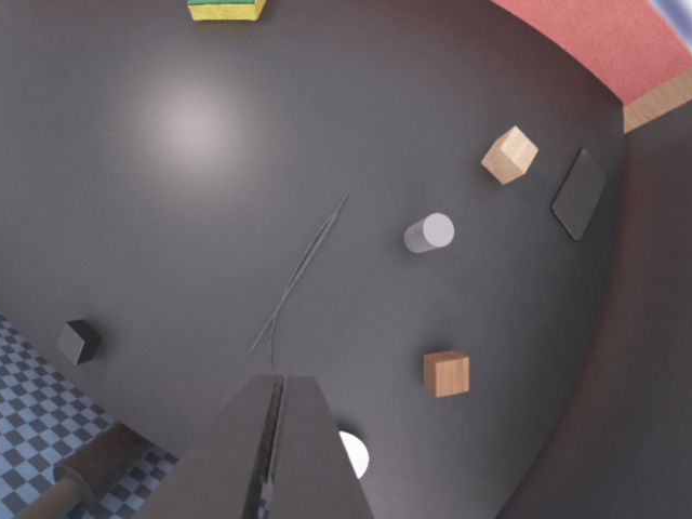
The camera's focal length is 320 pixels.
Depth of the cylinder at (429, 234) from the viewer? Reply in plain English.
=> It's about 28.7cm away.
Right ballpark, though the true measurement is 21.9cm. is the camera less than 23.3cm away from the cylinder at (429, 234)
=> Yes
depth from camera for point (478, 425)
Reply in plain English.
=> 26.4cm from the camera.
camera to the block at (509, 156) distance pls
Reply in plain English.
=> The camera is 24.5cm from the block at (509, 156).
